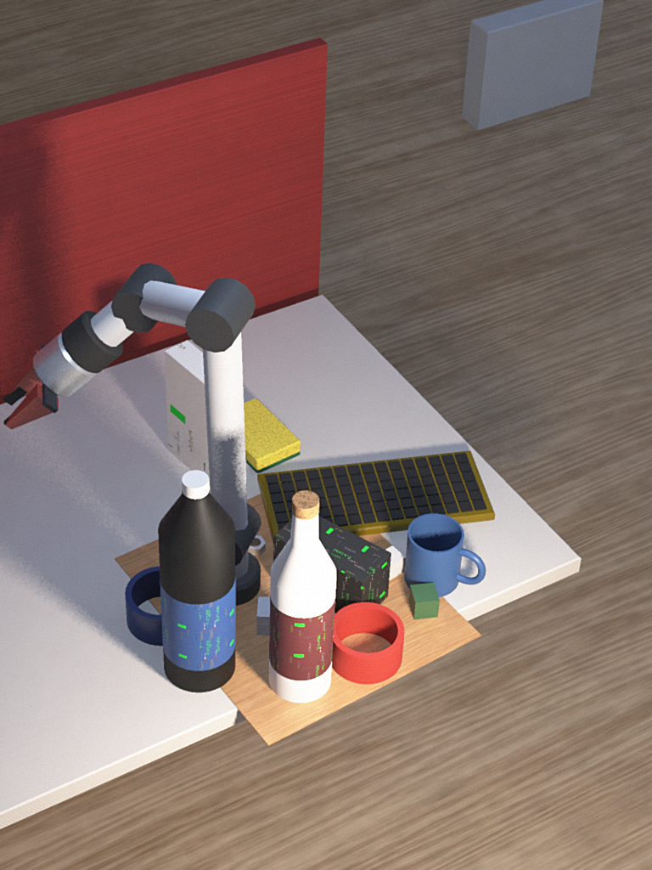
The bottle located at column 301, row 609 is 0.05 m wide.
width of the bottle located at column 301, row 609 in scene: 0.05 m
